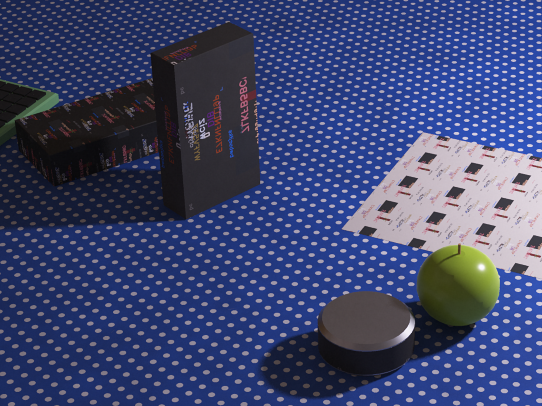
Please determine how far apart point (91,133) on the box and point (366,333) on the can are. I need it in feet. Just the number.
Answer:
1.5
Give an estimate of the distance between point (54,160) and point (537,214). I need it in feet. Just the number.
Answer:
1.6
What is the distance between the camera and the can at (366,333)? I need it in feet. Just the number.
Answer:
4.3
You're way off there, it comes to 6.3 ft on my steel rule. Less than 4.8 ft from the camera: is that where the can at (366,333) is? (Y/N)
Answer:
N
